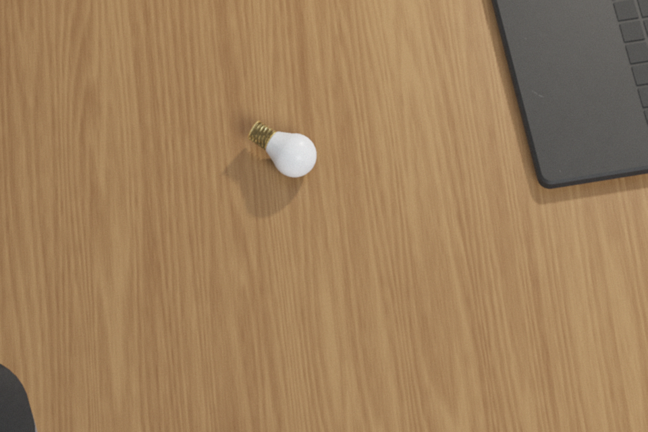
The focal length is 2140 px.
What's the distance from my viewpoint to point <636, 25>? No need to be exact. The depth is 1.6 m.
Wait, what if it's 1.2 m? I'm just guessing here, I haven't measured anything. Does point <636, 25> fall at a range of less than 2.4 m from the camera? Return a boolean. true
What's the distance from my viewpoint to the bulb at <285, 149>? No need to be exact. I'd say 1.6 m.
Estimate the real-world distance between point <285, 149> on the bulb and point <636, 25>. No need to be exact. Looks like 0.3 m.
